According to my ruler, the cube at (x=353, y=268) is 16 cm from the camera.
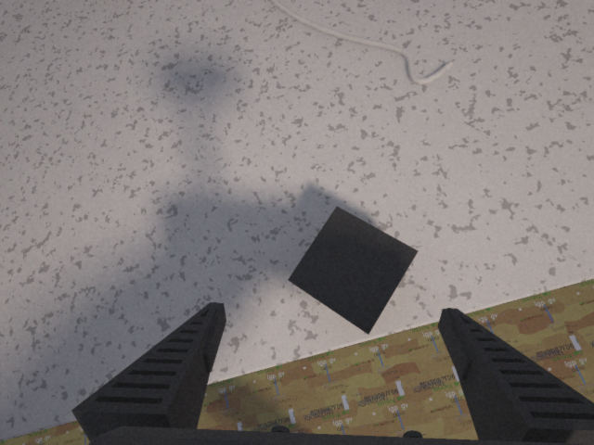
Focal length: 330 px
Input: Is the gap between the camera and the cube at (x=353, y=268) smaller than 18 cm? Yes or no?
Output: Yes
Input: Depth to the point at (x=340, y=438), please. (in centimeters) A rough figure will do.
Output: Approx. 6 cm
